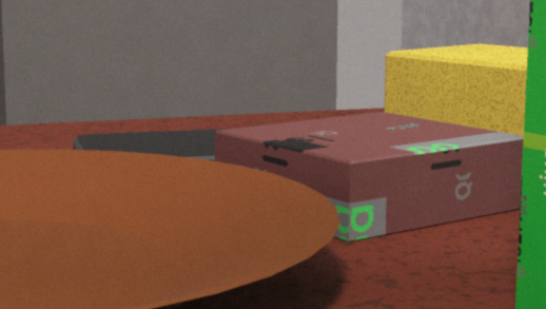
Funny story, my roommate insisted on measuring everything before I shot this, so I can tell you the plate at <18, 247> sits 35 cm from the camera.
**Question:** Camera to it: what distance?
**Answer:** 35 cm

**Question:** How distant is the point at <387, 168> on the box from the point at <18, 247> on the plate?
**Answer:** 12.1 cm

